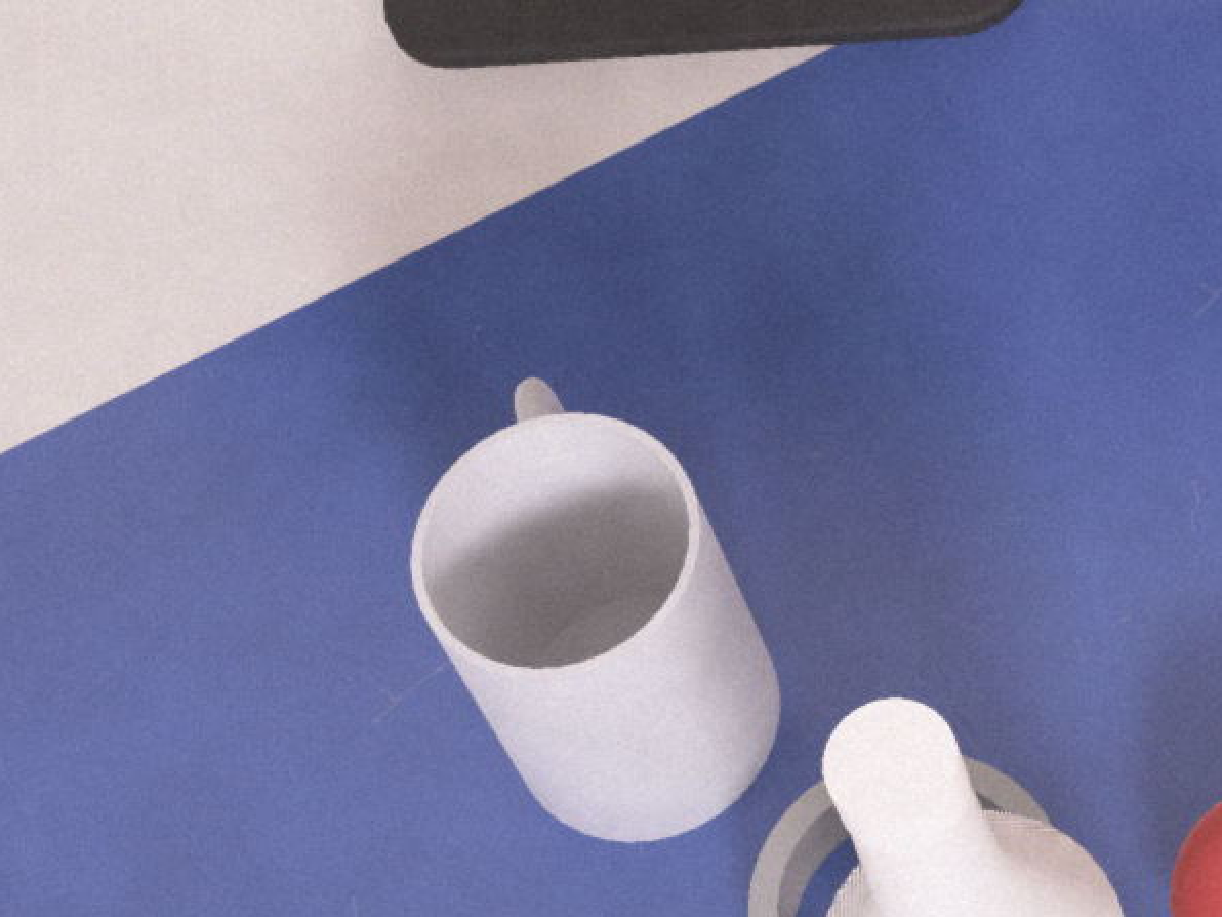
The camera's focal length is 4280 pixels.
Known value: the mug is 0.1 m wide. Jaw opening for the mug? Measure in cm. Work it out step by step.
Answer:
True span = 10.0 cm (given)
Answer: 10.0 cm
